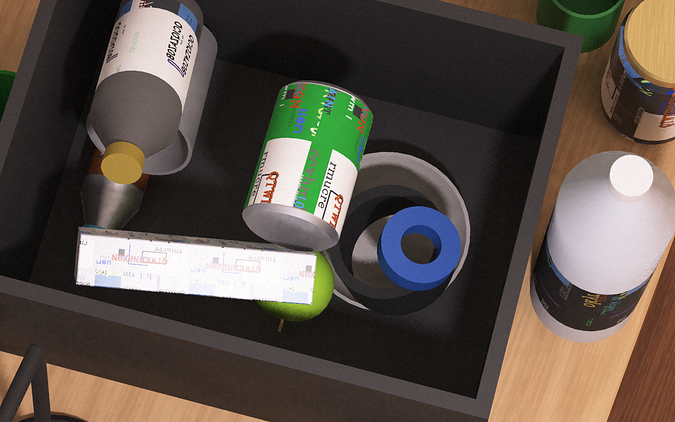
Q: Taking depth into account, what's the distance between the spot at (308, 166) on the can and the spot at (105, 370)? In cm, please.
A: 27 cm.
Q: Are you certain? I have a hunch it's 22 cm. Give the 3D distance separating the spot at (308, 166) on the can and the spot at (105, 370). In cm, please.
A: 27 cm.
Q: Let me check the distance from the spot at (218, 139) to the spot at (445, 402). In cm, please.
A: 39 cm.
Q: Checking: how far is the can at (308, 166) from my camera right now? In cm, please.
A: 165 cm.
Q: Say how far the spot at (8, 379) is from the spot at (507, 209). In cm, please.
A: 43 cm.
